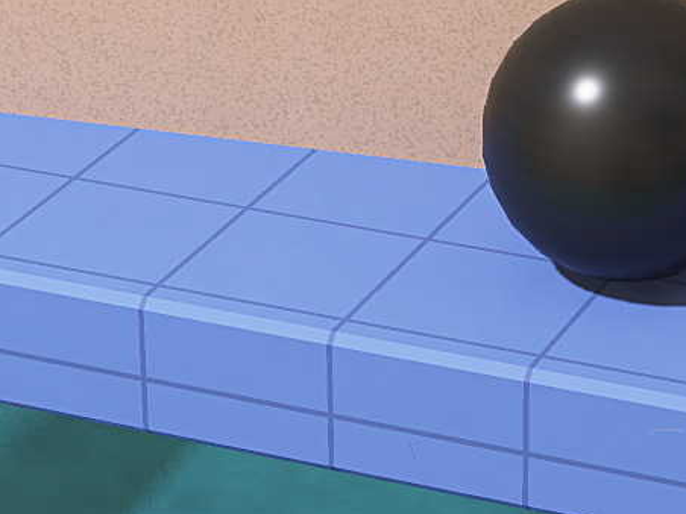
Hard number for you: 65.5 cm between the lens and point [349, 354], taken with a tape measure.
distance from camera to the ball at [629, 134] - 64 cm
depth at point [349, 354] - 65.5 cm
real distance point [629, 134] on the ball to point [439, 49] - 8.7 cm
